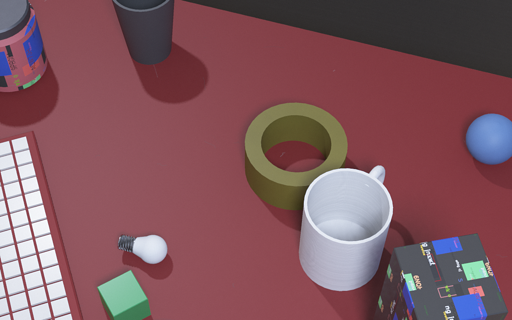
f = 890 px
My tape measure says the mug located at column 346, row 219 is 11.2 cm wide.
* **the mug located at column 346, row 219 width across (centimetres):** 11.2
